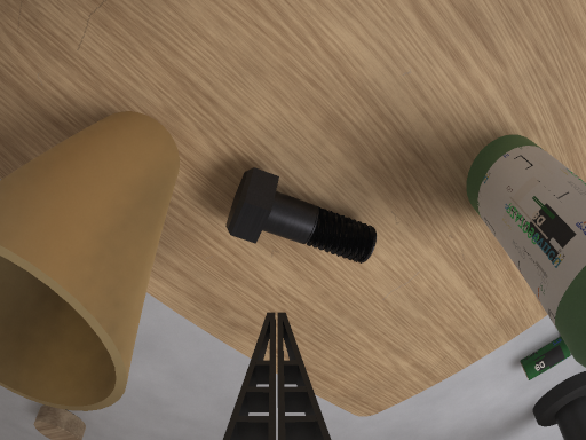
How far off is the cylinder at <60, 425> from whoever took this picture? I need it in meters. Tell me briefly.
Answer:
0.3 m from the camera.
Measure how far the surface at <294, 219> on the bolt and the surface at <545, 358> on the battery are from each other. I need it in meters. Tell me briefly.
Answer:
Looks like 0.266 m.
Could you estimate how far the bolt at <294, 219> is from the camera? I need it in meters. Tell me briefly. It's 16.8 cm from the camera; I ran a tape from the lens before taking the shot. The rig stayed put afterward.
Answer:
Using the given value, 0.168 m.
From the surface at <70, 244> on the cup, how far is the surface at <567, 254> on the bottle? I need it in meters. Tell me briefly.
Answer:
It comes to 0.152 m.
